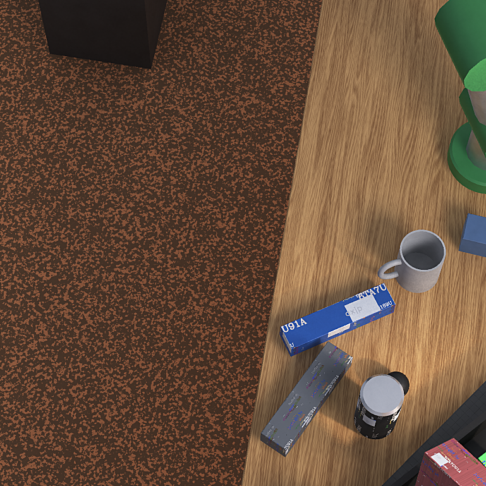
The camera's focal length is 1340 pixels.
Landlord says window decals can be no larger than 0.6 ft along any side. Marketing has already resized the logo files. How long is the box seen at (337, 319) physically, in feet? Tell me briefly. Probably 0.6 ft.
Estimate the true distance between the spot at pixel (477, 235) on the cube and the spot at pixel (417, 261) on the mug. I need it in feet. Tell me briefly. roughly 0.4 ft
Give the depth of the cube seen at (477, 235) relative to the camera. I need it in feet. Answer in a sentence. That's 7.3 ft.
